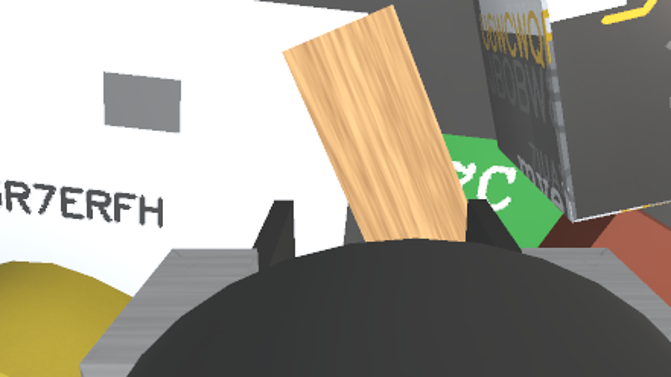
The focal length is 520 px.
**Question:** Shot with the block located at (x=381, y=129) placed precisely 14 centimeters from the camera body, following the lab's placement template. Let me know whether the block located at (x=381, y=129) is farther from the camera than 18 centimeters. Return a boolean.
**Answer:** false

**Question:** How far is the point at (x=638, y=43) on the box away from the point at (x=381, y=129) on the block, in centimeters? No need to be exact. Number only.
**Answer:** 7

